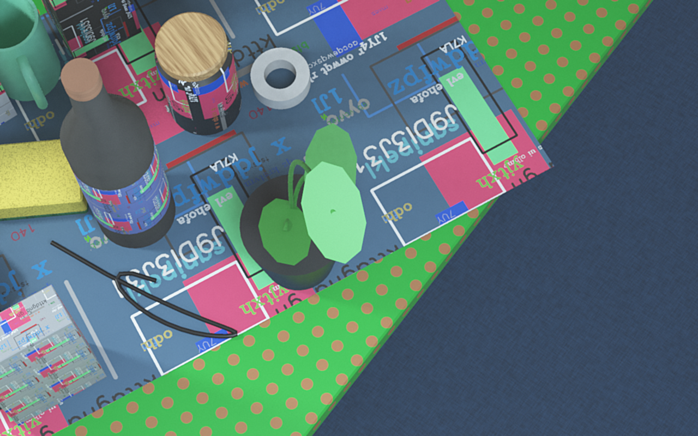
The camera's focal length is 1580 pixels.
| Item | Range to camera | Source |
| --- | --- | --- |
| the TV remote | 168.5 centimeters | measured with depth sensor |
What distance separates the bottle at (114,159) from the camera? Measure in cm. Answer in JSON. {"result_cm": 132.3}
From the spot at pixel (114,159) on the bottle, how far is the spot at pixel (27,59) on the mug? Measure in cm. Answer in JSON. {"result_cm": 22.3}
